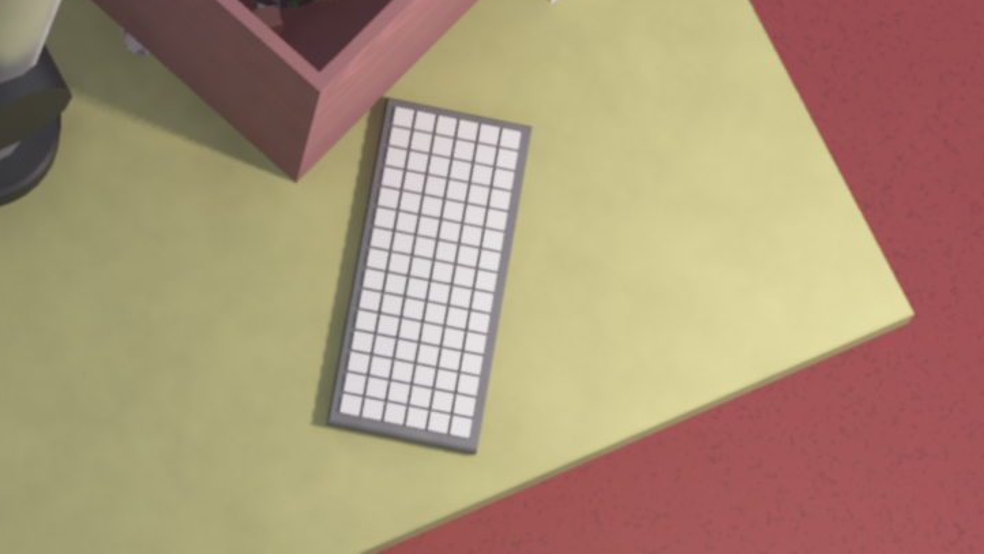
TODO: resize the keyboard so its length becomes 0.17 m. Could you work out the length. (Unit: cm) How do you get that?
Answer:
Distance from the camera ~ 380.0 cm
Endpoints: (401, 440), (461, 112)
Size in the image = sqrt((461 - 401)**2 + (440 - 112)**2) = 333 px
Focal length ~ 4420 px
True size = distance from the camera * size in the image / focal length = 380.0 * 333 / 4420 = 28.6 cm
